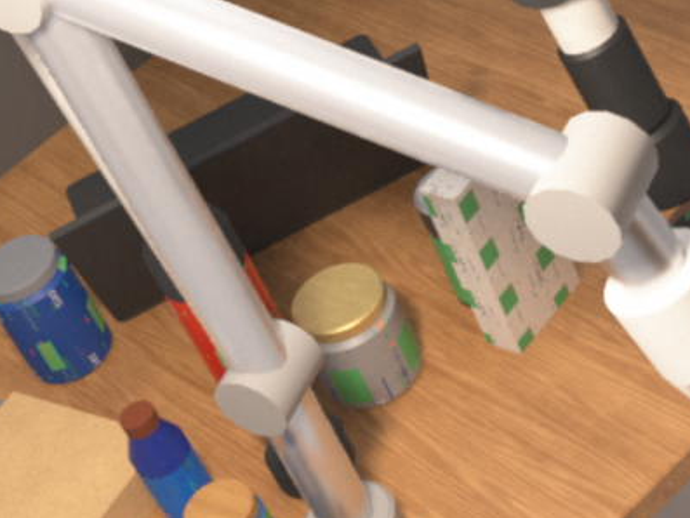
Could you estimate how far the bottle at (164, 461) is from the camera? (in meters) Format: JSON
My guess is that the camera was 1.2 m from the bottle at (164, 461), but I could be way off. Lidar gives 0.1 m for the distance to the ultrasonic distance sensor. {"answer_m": 1.58}
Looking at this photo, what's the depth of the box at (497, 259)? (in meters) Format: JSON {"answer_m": 1.59}
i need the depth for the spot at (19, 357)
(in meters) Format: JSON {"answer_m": 1.89}
